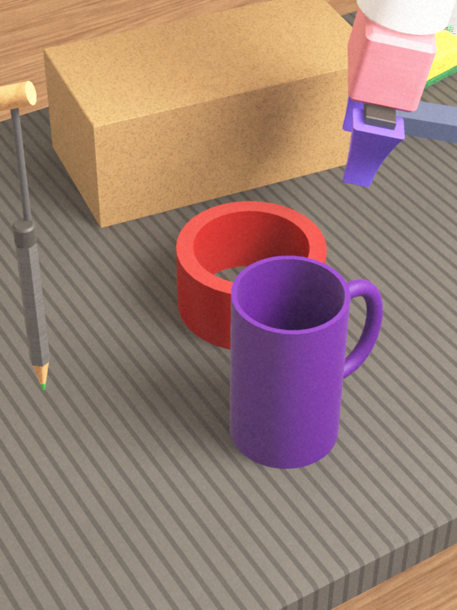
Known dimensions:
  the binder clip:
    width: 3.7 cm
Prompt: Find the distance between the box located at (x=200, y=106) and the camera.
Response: 91.4 cm

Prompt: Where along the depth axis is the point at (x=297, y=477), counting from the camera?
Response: 77 cm

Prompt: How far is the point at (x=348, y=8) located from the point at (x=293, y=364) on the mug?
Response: 211.5 cm

